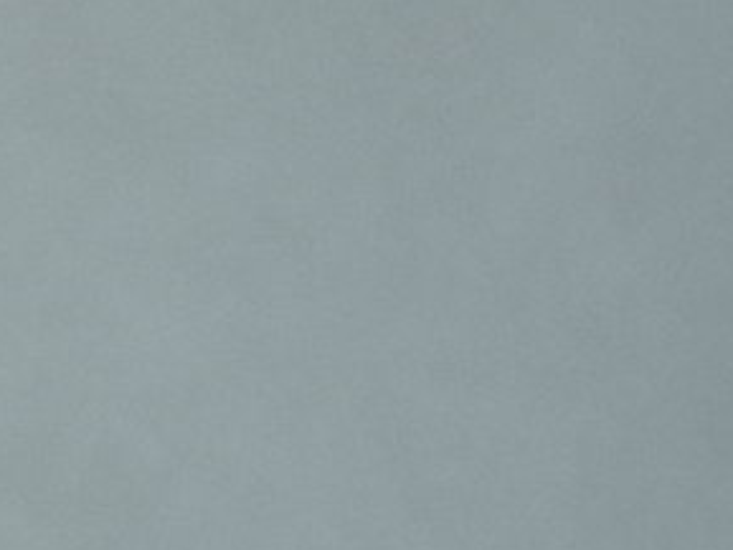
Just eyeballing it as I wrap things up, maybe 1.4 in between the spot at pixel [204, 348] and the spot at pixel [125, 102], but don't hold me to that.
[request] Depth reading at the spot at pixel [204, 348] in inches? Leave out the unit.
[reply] 8.8
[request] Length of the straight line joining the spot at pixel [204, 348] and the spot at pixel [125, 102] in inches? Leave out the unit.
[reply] 1.6
